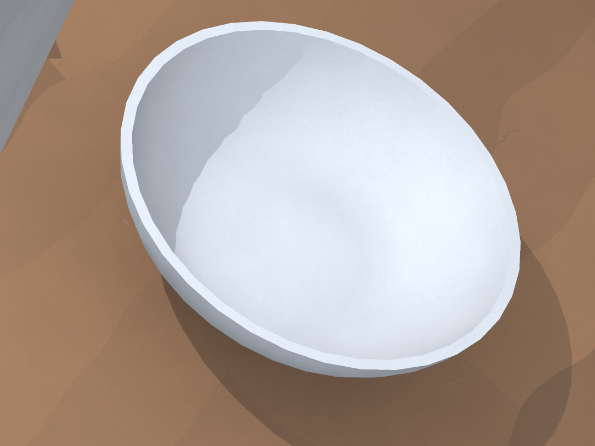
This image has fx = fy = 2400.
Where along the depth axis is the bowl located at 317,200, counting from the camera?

Looks like 0.652 meters.

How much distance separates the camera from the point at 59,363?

The point at 59,363 sits about 0.591 meters away.

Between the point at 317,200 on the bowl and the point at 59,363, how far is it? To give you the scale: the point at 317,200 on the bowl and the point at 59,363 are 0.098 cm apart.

I think there's been a mix-up: it looks like 0.098 meters, not 0.098 cm.

